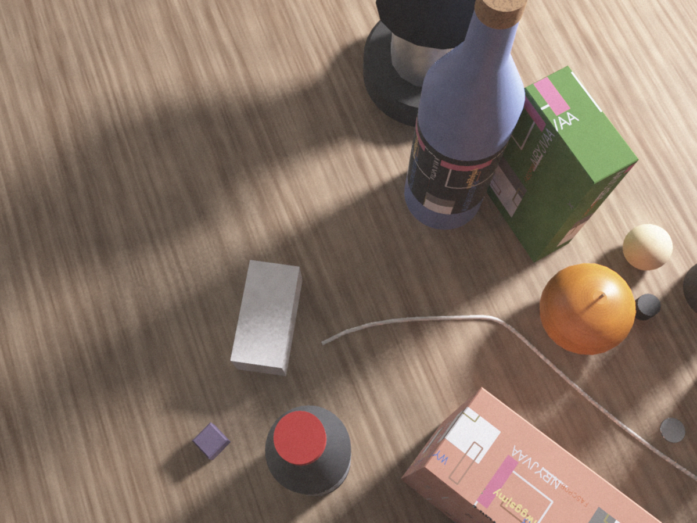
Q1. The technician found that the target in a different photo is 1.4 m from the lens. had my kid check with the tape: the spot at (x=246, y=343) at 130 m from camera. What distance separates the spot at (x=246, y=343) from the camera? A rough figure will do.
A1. 130 m can't be right. It looks like about 0.64 m.

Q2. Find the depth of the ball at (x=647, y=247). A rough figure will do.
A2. 0.66 m

